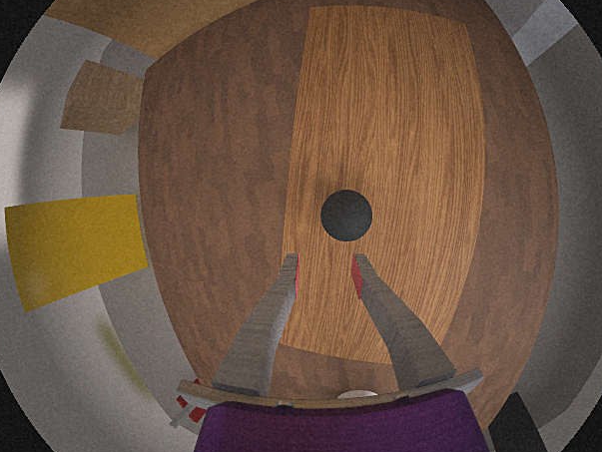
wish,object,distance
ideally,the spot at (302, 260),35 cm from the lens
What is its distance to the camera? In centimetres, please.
It's about 27.7 cm away.
